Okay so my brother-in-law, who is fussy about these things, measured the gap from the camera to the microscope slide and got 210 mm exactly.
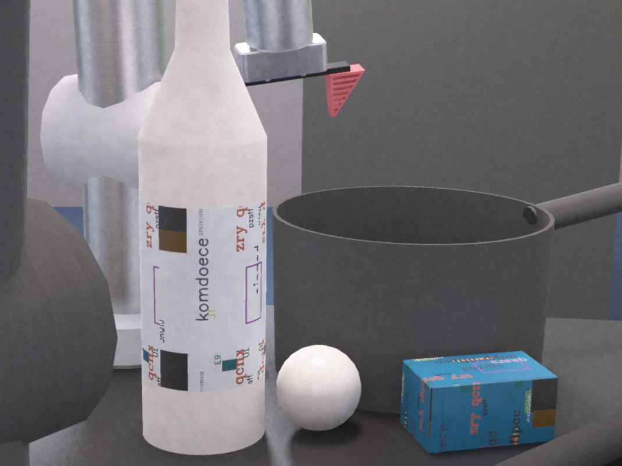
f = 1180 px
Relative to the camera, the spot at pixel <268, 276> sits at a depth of 3454 mm.
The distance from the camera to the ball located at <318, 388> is 718 mm.
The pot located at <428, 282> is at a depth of 753 mm.
